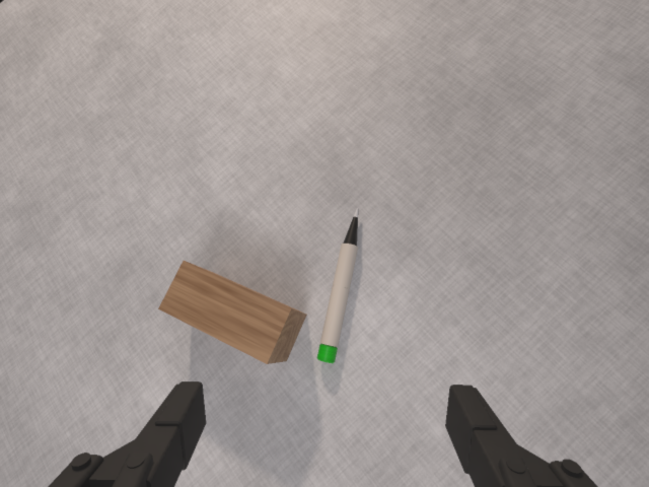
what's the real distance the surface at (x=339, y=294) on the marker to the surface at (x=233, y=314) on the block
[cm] 6.8 cm
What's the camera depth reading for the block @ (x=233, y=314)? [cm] 21.8 cm
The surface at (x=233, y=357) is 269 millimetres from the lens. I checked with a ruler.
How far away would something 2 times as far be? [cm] 53.8 cm
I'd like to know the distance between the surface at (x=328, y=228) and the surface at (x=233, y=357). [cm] 12.1 cm
